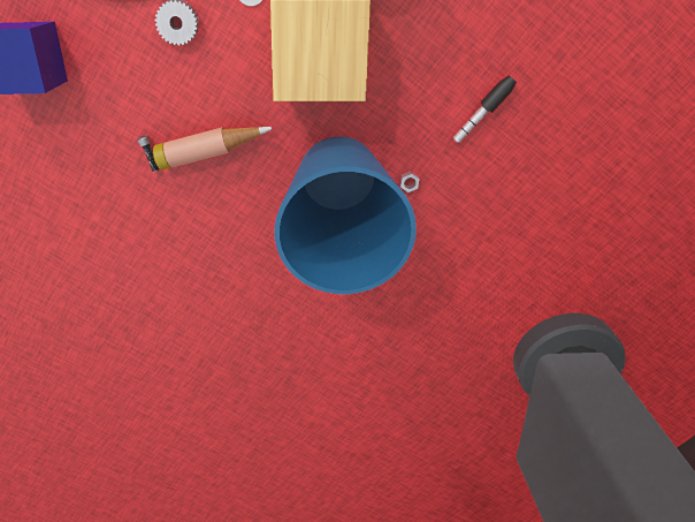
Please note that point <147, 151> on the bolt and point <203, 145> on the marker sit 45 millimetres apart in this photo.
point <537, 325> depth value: 507 millimetres
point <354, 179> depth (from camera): 431 millimetres
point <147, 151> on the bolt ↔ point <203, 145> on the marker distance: 45 millimetres
